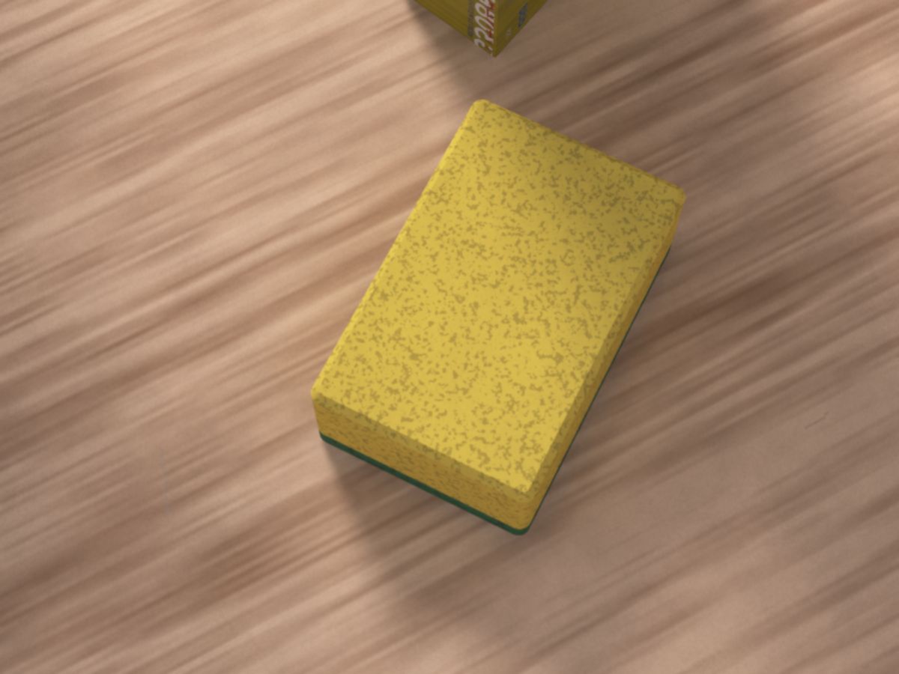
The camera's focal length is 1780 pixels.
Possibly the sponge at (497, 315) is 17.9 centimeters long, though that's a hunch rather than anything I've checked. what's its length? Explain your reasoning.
Depth ≈ 47.3 cm
Opposite edges: (408, 482), (580, 142)
Size in pixels = √((580 − 408)² + (482 − 142)²) = 381 px
Physical size = depth × size in pixels ÷ focal length = 47.3 × 381 ÷ 1780 = 10.1 cm
